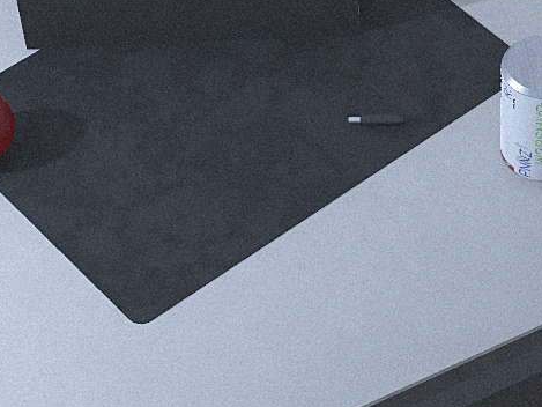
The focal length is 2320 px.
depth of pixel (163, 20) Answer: 2.08 m
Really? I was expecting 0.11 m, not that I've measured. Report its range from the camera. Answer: 2.08 m
